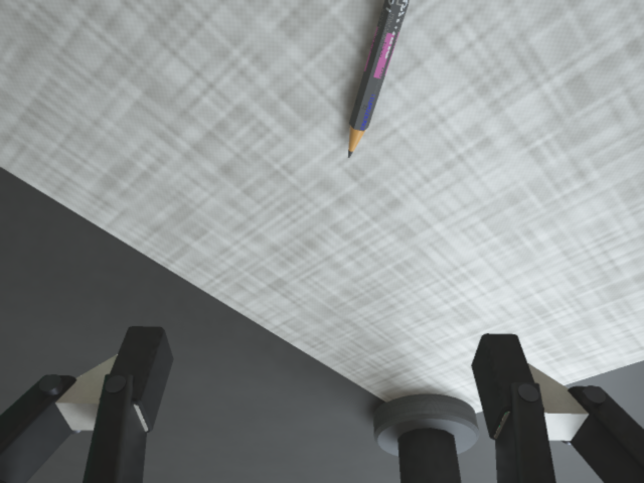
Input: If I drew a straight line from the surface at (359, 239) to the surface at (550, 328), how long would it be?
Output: about 15.7 cm
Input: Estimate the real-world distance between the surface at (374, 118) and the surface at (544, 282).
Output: about 15.9 cm
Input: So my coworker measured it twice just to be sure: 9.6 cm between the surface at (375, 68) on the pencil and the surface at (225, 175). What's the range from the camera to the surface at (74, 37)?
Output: about 20.3 cm
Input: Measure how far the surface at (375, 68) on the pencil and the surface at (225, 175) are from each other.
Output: 9.6 cm
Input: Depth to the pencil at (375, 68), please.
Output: about 19.9 cm
